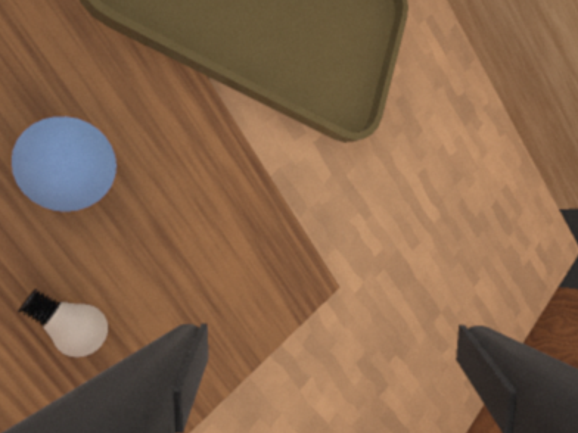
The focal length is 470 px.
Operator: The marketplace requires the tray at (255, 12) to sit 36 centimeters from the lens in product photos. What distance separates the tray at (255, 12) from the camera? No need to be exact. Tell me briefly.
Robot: It's 38 centimeters away.
